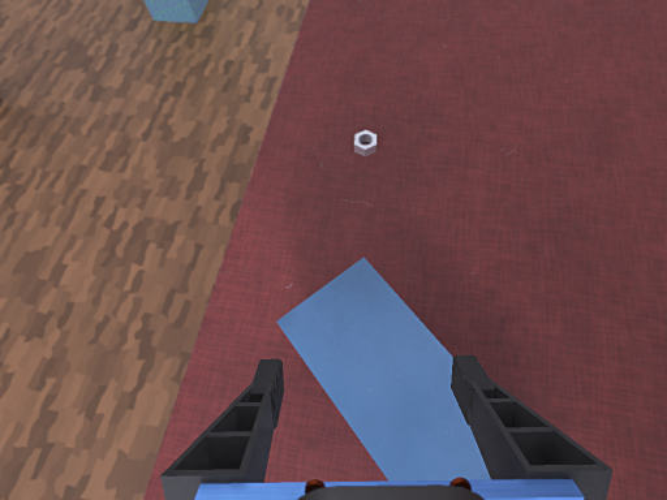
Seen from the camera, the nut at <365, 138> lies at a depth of 14 inches.
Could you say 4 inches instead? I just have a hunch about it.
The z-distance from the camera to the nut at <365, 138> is 14 inches.
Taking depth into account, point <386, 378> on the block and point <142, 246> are 45 inches apart.
